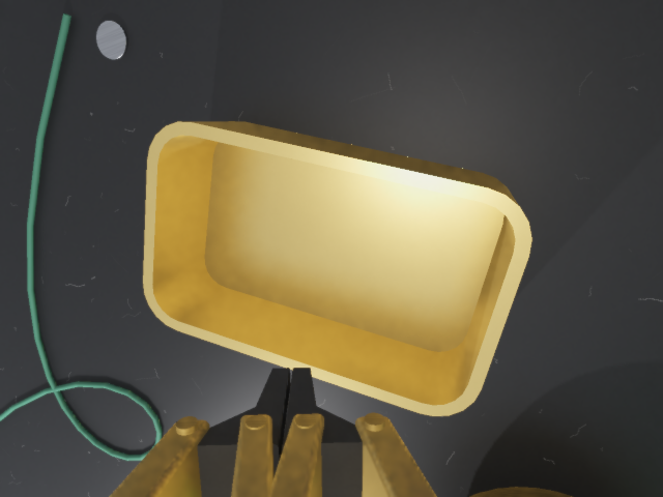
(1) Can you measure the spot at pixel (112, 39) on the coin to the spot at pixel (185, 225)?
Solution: The spot at pixel (112, 39) on the coin and the spot at pixel (185, 225) are 128 millimetres apart.
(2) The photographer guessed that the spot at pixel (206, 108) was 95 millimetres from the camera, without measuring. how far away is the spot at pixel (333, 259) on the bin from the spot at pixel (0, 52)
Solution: The direct distance between the spot at pixel (333, 259) on the bin and the spot at pixel (0, 52) works out to 277 millimetres.
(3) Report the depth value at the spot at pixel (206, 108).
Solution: The spot at pixel (206, 108) is at a depth of 269 millimetres.
